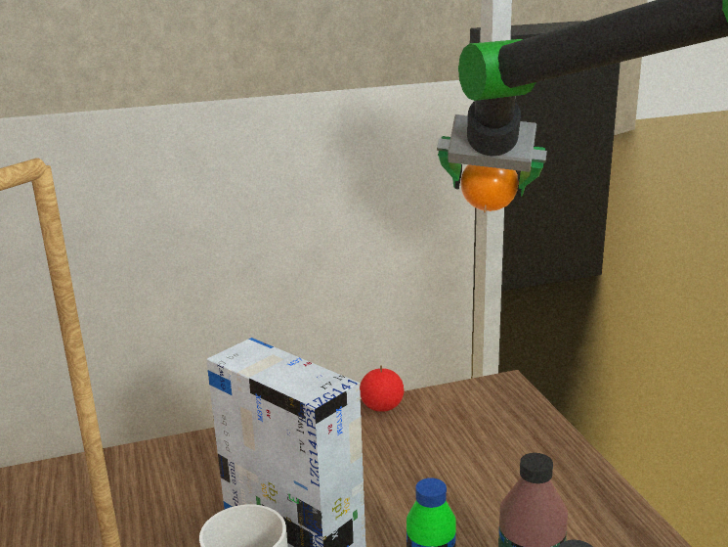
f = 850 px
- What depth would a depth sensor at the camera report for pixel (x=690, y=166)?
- approximately 4.93 m
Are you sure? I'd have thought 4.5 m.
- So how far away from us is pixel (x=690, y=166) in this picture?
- approximately 4.93 m
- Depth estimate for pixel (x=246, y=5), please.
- approximately 3.651 m
